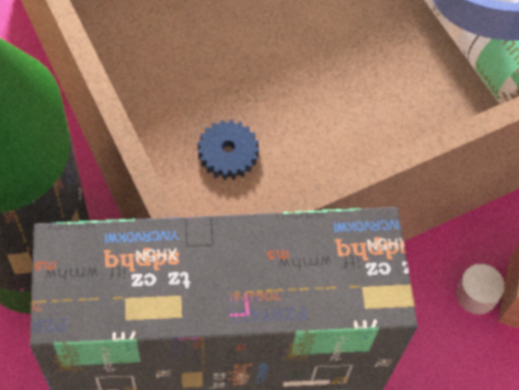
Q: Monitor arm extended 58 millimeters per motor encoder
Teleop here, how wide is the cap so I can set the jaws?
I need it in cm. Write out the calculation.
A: Distance ≈ 62.3 cm
Endpoints: (462, 278), (496, 300)
Size in the image = √((496 - 462)² + (300 - 278)²) = 40 px
Focal length ≈ 1020 px
Real size = distance × size in the image / focal length = 62.3 × 40 / 1020 = 2.4 cm
